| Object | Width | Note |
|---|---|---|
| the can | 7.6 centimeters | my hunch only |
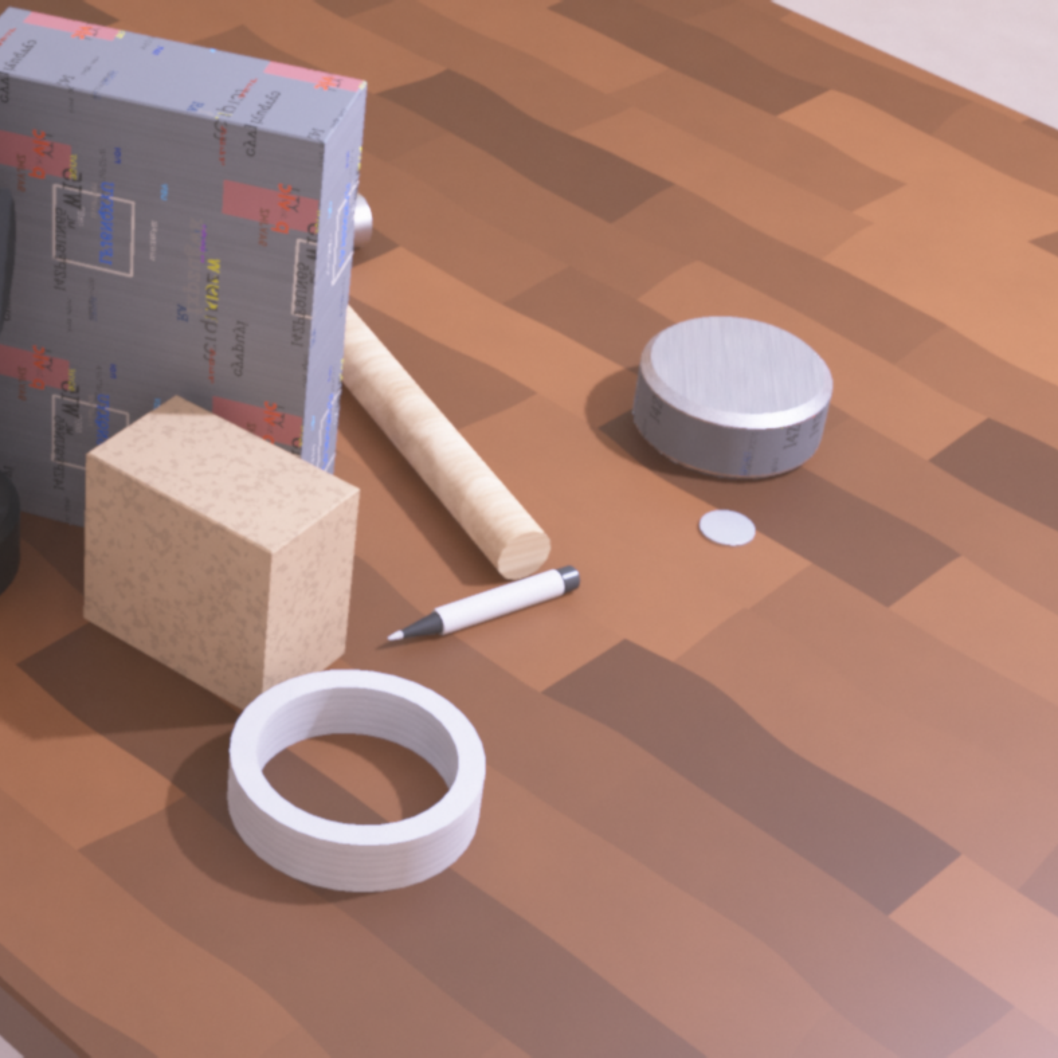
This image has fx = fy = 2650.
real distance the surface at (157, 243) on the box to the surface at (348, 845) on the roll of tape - 24.7 centimeters.
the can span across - 8.3 centimeters.
